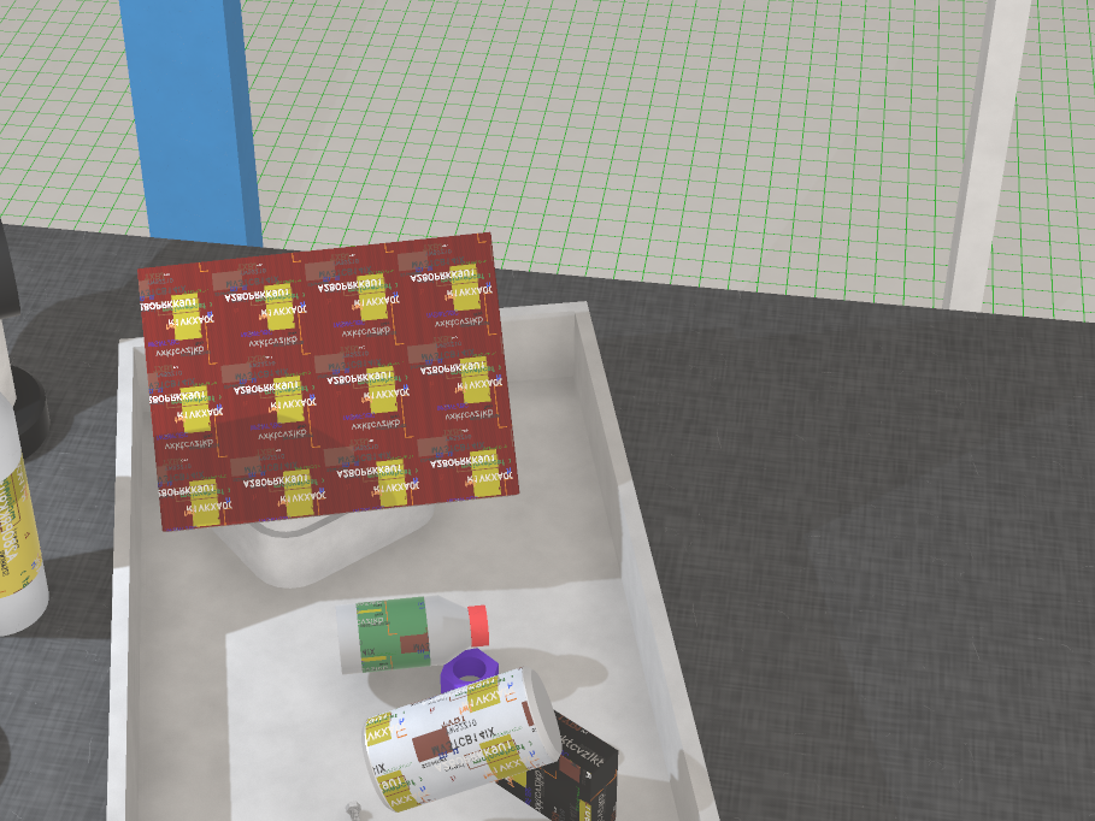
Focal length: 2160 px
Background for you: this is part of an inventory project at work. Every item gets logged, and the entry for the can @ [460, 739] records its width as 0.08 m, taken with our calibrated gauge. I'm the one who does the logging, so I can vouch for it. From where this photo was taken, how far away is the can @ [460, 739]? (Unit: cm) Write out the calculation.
True size = 8.0 cm (as stated)
Opposite edges: (444, 692), (475, 786)
Apparent size = sqrt((475 - 444)**2 + (786 - 692)**2) = 99 px
Distance = focal length * true size / apparent size = 2160 * 8.0 / 99 = 174.5 cm
